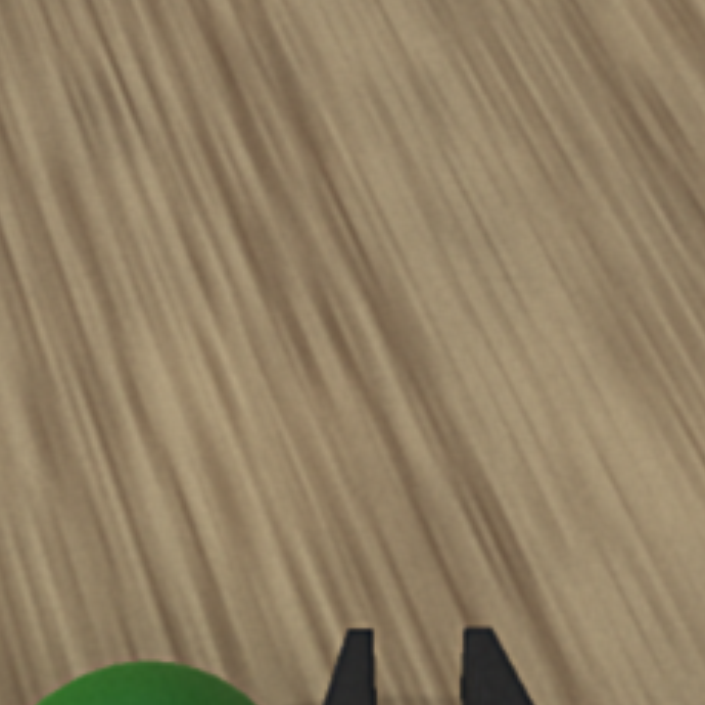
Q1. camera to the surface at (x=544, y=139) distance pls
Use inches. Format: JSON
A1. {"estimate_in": 7}

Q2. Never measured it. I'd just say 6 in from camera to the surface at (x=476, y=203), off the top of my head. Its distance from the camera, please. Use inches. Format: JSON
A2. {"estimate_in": 7}

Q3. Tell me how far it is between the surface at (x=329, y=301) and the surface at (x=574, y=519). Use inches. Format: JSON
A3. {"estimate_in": 2}

